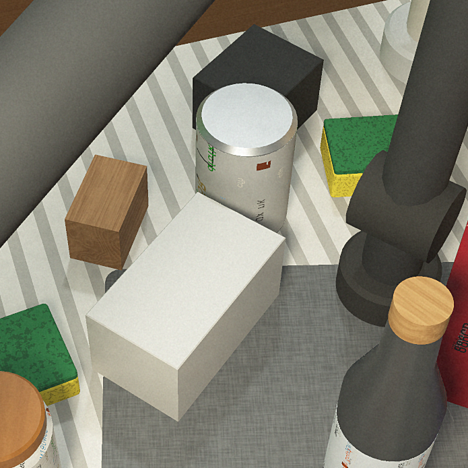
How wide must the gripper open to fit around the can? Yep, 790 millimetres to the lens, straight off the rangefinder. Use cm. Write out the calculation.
Distance from the camera = 79.0 cm (your figure)
Edge pixels: (196, 150), (292, 161)
Apparent size = √((292 − 196)² + (161 − 150)²) = 97 px
Focal length ≈ 1080 px
Real size = distance from the camera × apparent size / focal length = 79.0 × 97 / 1080 = 7.1 cm
